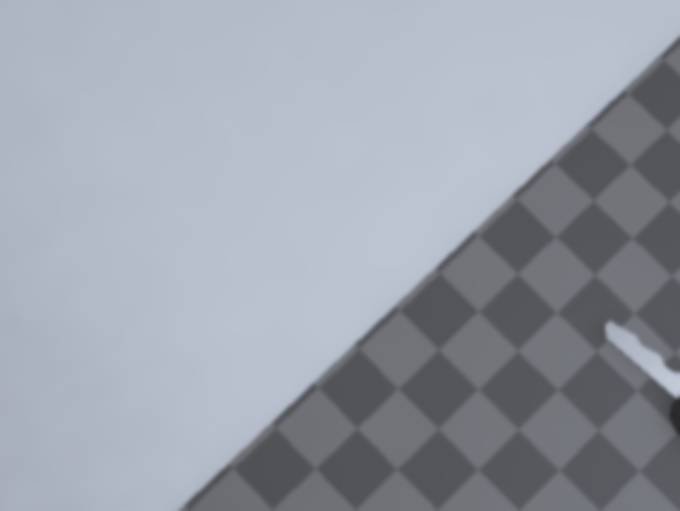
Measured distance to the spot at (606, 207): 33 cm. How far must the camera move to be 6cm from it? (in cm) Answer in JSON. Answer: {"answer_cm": 27}
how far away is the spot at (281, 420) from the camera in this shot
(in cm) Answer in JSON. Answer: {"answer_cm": 31.8}
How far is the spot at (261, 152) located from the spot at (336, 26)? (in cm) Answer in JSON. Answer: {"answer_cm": 5.6}
